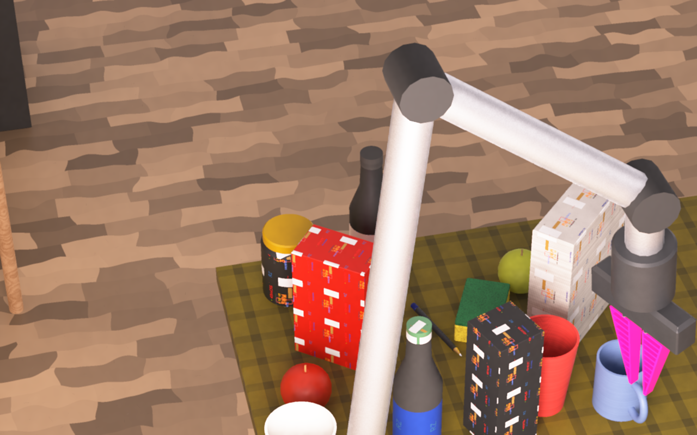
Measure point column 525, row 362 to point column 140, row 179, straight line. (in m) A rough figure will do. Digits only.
1.9
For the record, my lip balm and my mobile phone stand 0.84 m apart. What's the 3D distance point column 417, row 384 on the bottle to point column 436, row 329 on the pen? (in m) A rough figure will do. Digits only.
0.3
